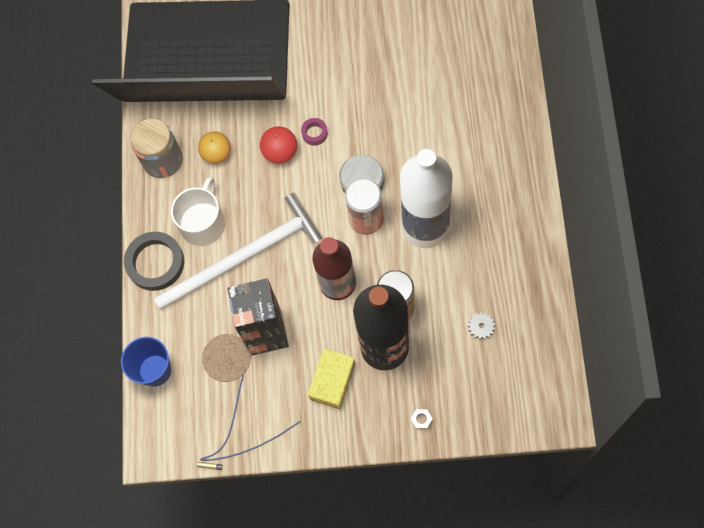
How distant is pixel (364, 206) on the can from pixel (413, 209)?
0.11 metres
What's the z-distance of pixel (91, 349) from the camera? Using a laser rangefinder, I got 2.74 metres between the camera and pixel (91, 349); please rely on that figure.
2.74 metres
